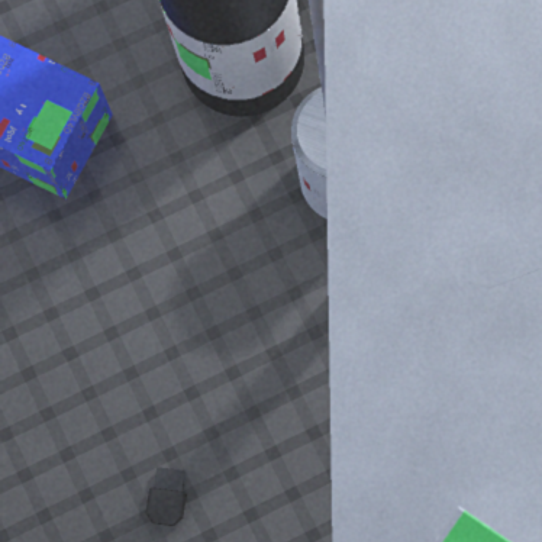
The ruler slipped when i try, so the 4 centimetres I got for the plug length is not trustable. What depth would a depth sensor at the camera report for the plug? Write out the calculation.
Physical size ≈ 3.6 cm
Opposite edges: (163, 523), (170, 470)
Apparent size = √((170 − 163)² + (523 − 470)²) = 53 px
Focal length ≈ 2450 px
Distance from the camera = focal length × physical size ÷ apparent size = 2450 × 3.6 ÷ 53 = 166.4 cm
